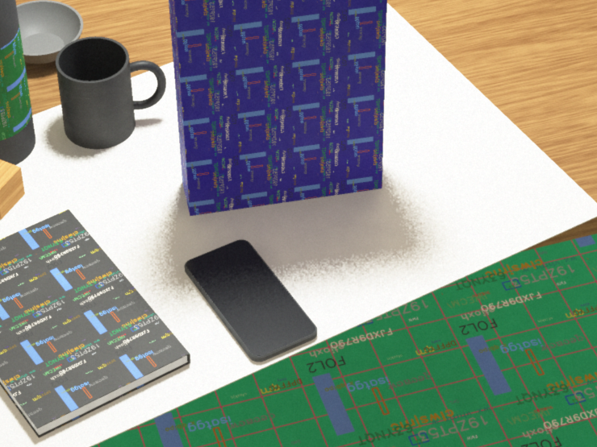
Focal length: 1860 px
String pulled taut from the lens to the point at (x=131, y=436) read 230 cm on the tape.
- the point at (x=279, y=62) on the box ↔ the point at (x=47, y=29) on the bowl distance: 38 cm.
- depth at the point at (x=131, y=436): 230 cm.
